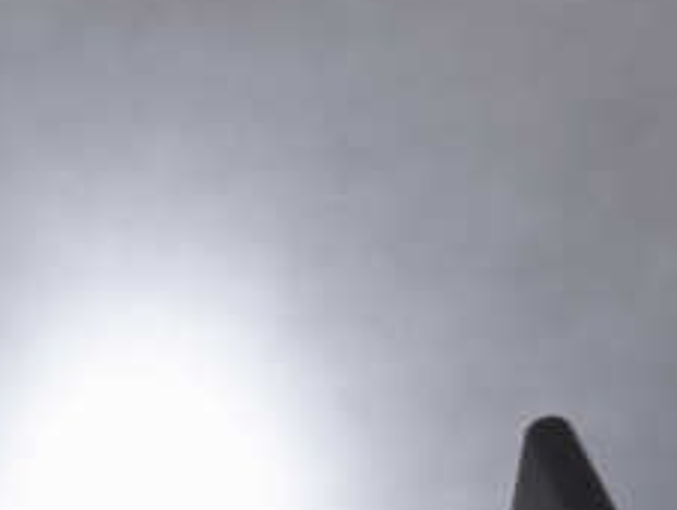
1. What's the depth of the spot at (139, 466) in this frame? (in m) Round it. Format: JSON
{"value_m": 0.37}
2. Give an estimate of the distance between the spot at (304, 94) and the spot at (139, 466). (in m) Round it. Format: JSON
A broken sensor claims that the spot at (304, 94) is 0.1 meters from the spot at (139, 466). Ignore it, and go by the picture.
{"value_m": 0.15}
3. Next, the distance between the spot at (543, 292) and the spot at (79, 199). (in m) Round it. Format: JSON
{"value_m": 0.16}
